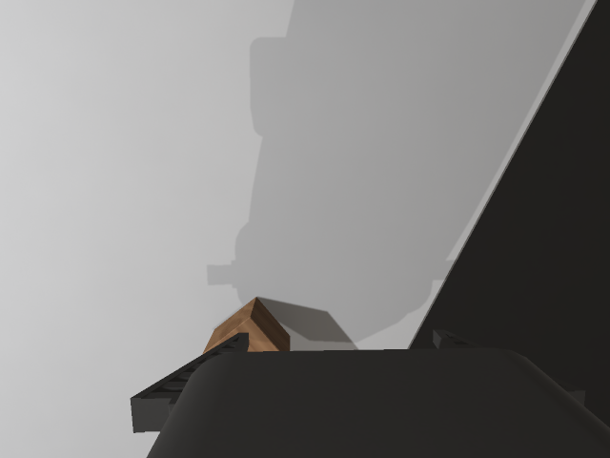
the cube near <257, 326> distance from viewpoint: 189mm.
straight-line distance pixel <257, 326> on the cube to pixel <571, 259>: 1323mm.
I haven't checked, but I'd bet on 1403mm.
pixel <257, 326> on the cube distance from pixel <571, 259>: 1323mm.
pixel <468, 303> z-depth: 1217mm.
